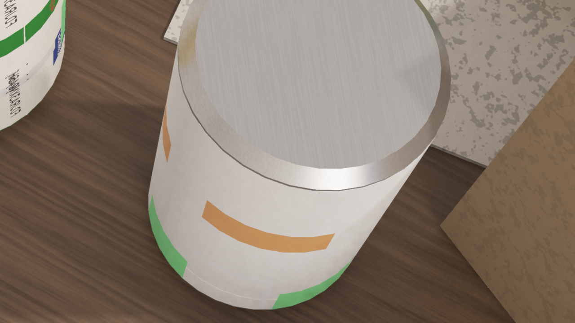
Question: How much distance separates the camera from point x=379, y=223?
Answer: 16.7 inches

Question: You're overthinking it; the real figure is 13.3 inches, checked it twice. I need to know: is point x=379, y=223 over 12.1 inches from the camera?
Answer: yes

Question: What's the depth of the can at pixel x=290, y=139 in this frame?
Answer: 9.6 inches

